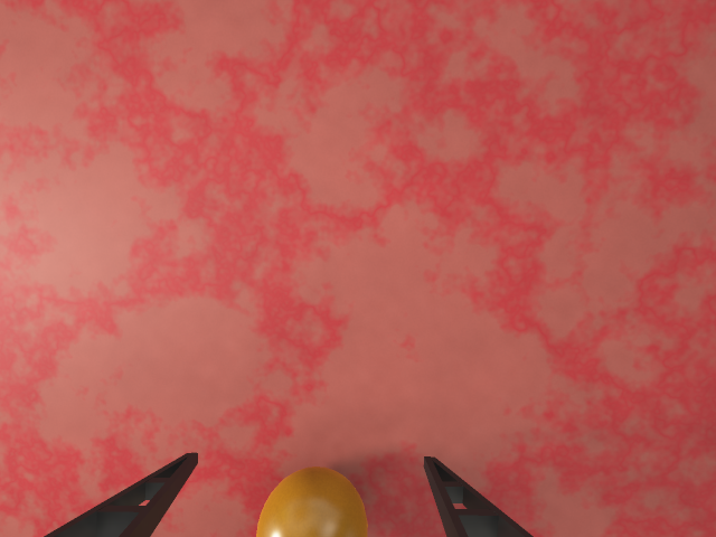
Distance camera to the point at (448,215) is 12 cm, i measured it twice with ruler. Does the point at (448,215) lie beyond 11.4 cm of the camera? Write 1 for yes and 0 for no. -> 1
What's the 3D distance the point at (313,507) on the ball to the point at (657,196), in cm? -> 15
